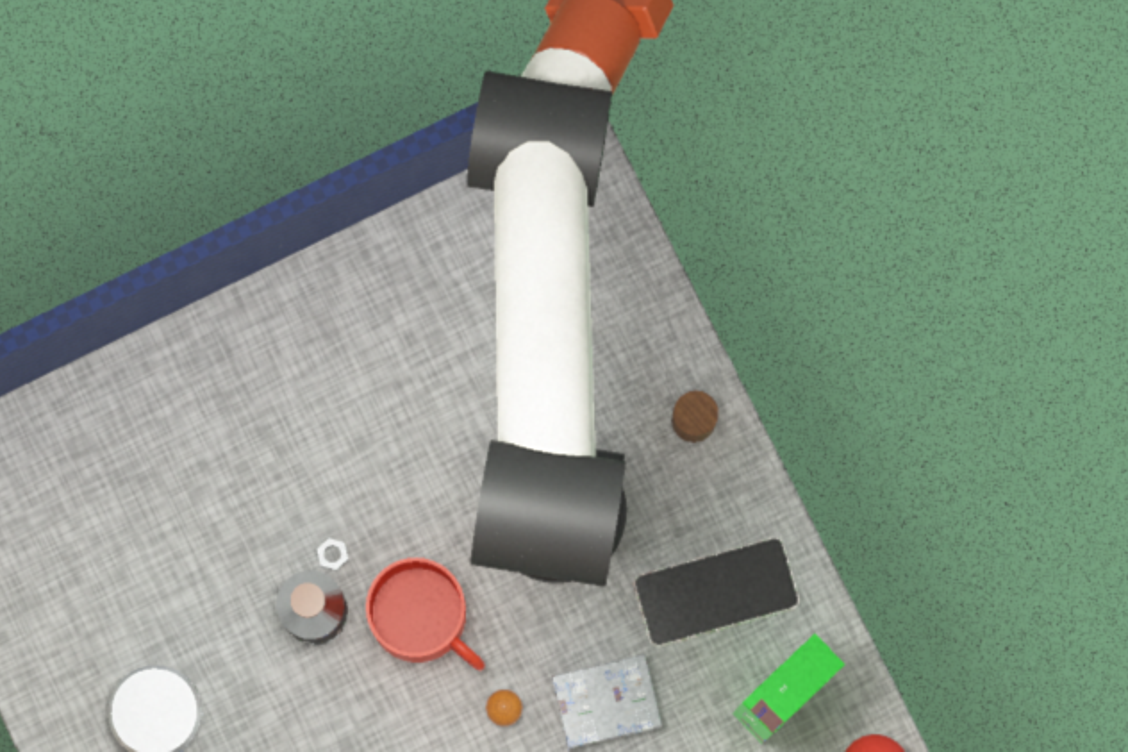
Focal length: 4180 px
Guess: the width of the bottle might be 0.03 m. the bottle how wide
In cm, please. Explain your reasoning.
Depth ≈ 374.3 cm
Edge pixels: (286, 581), (338, 633)
Apparent size = √((338 − 286)² + (633 − 581)²) = 74 px
Physical size = depth × apparent size / focal length = 374.3 × 74 / 4180 = 6.6 cm
